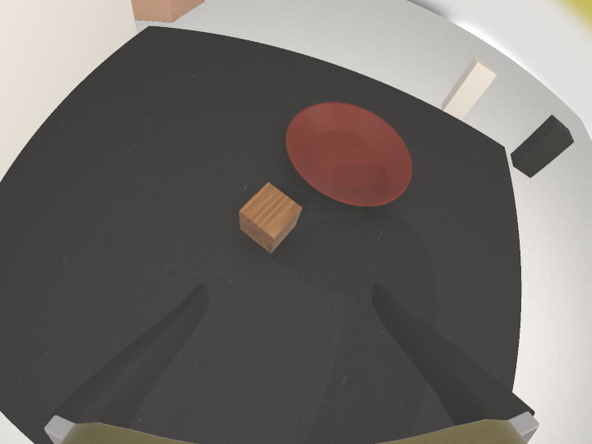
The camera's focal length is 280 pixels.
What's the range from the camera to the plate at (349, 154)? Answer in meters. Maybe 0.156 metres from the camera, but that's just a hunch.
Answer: 0.338 metres.
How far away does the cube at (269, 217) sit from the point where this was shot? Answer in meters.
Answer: 0.244 metres.
